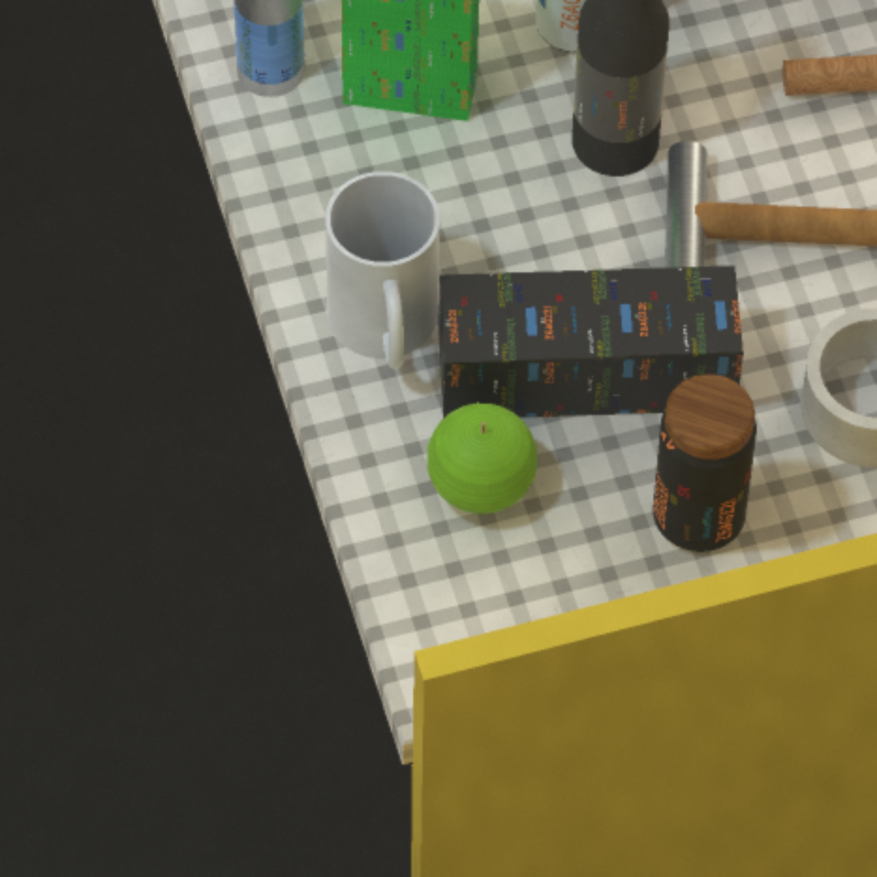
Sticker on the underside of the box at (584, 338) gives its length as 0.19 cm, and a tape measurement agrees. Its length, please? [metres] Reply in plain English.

It looks closer to 0.19 m, so I'd double-check that 0.19 cm.

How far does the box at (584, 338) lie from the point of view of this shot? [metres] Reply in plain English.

Estimated at 3.03 m.

